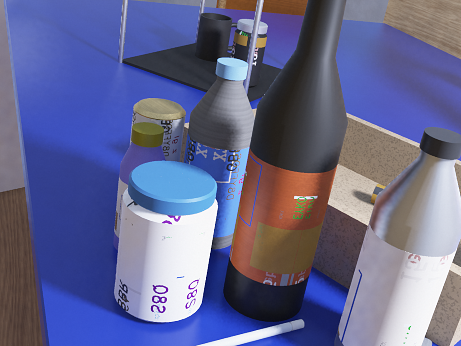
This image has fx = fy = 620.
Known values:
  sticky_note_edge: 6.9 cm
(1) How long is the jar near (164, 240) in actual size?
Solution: 13.7 cm
